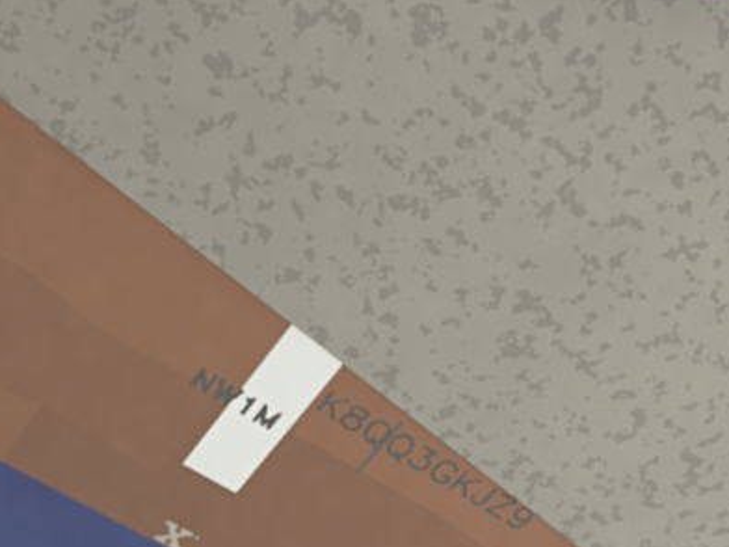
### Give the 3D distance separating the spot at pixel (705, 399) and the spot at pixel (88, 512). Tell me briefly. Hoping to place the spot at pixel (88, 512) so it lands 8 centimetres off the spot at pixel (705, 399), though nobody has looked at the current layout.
Somewhere around 50 centimetres.

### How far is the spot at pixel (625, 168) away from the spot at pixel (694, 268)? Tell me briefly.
~4 centimetres

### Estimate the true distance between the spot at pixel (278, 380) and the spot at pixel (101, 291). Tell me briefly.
Just about 6 centimetres.

